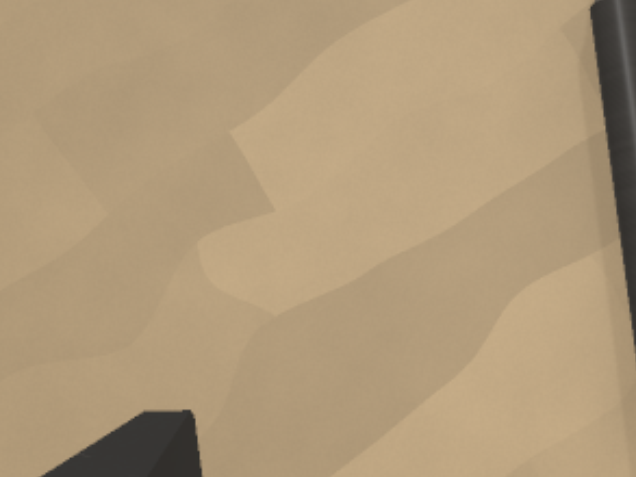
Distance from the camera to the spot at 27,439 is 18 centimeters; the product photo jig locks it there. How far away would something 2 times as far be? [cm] That comes to 36 centimeters.
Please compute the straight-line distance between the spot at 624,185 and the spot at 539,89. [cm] 2.6 centimeters
